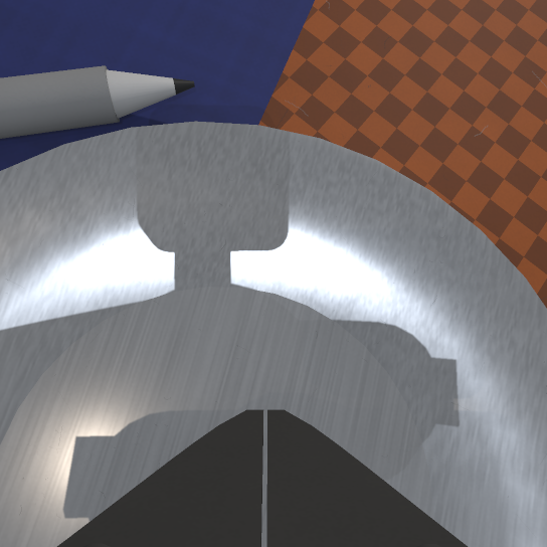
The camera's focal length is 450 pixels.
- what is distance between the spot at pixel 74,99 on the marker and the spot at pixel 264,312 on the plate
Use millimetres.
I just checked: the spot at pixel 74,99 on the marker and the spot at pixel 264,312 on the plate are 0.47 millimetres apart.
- I think there's been a mix-up: it looks like 77 millimetres, not 0.47 millimetres.
